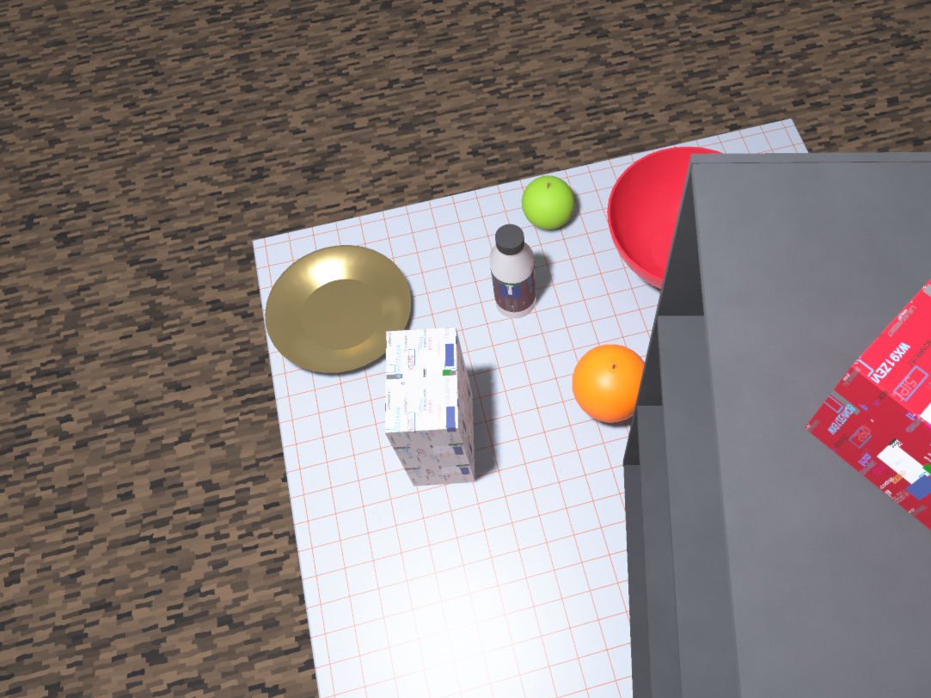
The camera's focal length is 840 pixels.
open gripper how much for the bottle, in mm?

46mm

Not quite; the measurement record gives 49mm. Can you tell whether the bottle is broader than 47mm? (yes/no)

yes

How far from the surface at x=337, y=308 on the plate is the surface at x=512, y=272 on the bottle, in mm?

247mm

